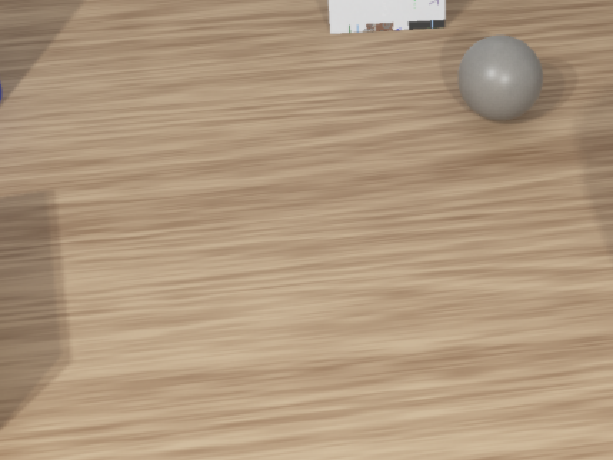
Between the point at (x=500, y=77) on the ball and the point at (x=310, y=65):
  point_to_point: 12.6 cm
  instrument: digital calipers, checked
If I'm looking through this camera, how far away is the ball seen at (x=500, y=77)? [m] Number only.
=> 0.891
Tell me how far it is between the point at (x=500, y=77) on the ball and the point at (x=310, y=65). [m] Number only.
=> 0.126
